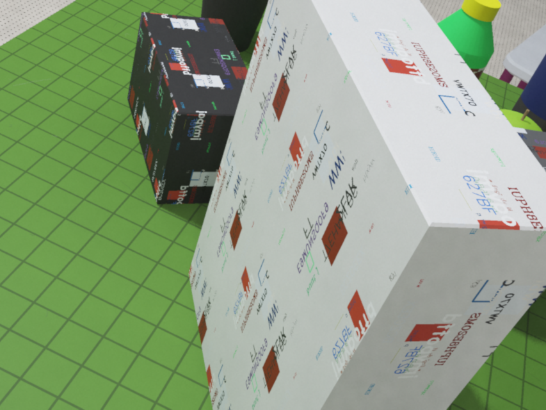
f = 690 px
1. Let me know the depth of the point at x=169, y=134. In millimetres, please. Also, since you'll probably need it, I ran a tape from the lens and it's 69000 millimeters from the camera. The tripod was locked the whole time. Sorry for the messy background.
69000 millimeters can't be right. It looks like about 448 millimeters.
